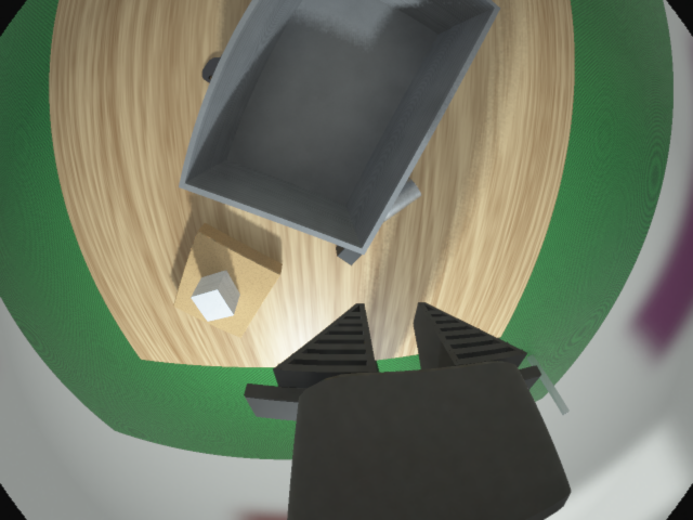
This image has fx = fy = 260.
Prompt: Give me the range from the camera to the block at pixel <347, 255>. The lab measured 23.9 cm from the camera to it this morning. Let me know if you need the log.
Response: 23.9 cm

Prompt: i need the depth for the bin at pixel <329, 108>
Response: 18.3 cm

